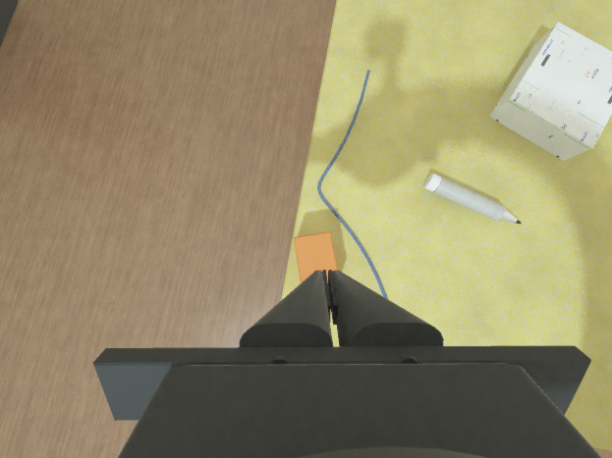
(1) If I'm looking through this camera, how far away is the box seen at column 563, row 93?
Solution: 27.5 cm.
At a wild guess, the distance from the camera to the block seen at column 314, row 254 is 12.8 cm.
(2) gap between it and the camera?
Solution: 24.1 cm.
